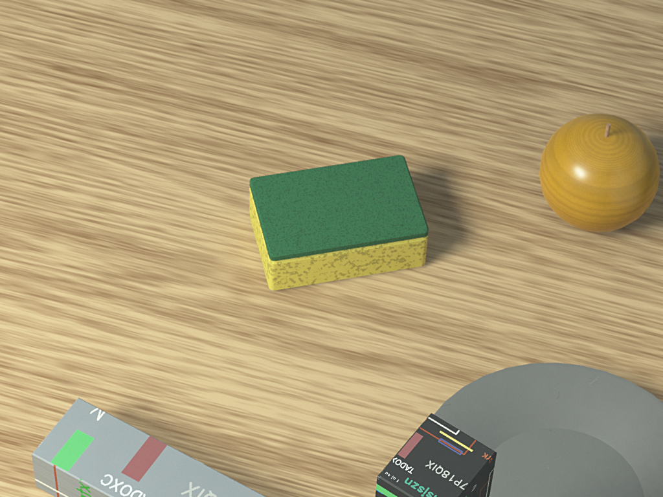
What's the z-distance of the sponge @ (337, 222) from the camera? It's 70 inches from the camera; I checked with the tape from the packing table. 70 inches
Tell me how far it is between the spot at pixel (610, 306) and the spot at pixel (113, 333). 16.5 inches
